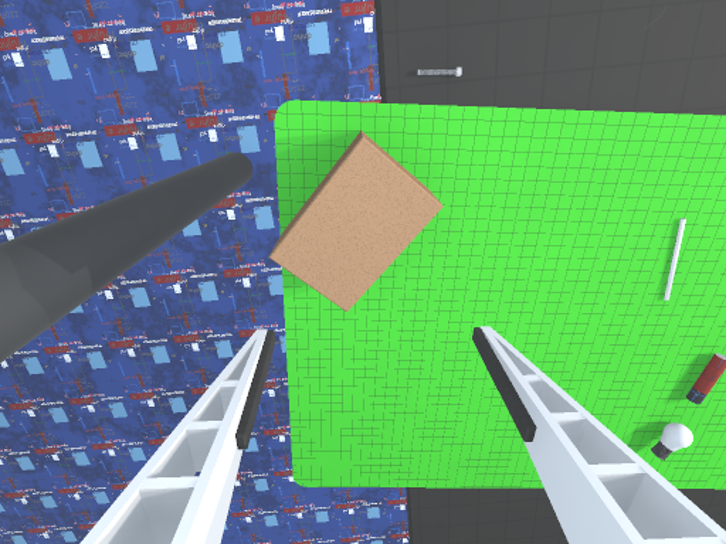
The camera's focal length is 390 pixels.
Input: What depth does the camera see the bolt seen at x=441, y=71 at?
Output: about 226 millimetres
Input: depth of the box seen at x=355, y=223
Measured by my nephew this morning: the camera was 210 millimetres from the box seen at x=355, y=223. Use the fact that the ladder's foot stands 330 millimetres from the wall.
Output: 210 millimetres
